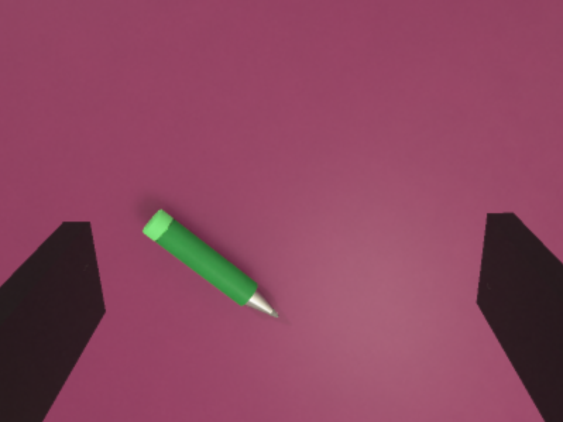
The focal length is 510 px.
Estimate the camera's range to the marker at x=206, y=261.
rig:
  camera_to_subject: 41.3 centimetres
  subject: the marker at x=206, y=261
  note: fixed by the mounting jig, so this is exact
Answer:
The depth is 41.3 centimetres.
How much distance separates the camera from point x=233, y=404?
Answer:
The camera is 48.5 centimetres from point x=233, y=404.
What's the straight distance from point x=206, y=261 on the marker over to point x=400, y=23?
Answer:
Straight line: 24.2 centimetres.
